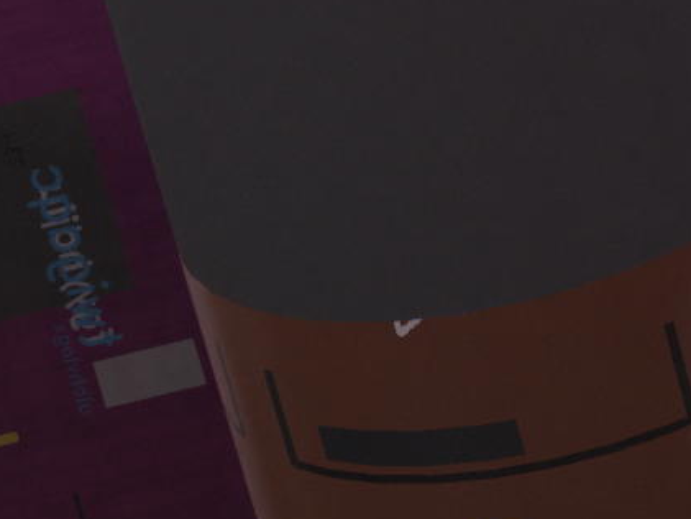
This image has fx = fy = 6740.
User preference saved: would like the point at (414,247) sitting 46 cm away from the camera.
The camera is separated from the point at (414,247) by 81.2 cm.
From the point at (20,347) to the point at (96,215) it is 2.6 cm.
